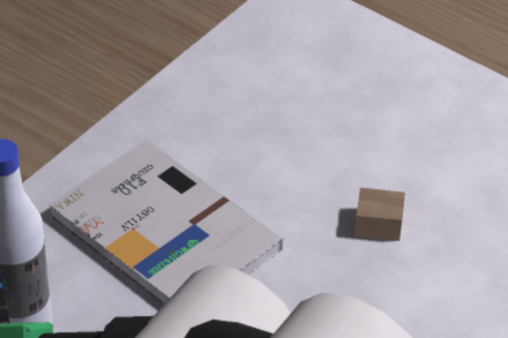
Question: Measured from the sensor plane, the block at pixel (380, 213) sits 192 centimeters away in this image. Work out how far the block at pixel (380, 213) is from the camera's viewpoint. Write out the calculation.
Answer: Depth = 192.0 cm (from the question)
There's nothing to calculate: the depth is 192.0 cm.
